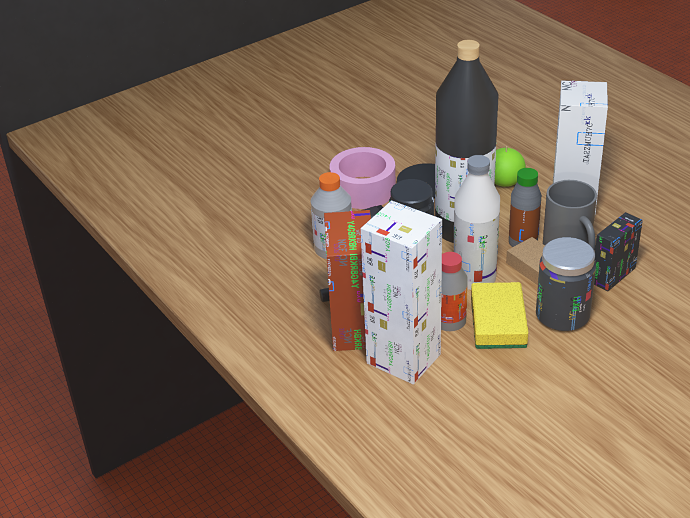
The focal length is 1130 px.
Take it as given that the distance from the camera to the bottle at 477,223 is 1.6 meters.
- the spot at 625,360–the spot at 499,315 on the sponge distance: 0.18 meters
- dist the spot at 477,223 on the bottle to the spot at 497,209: 0.03 meters
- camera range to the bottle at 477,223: 1.6 meters
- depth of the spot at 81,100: 2.15 meters
